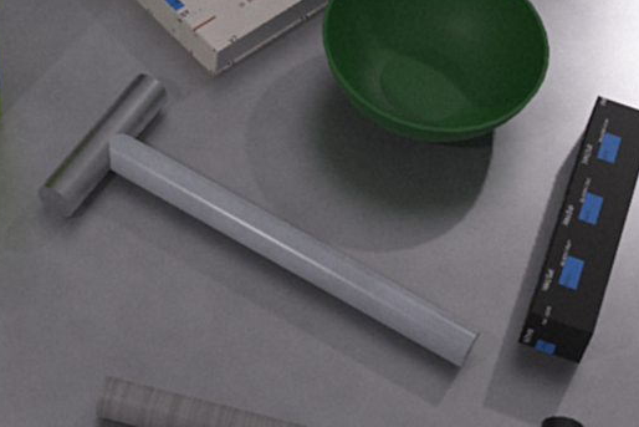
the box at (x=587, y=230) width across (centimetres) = 4.3
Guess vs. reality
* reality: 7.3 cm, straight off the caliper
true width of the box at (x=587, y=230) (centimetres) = 7.3
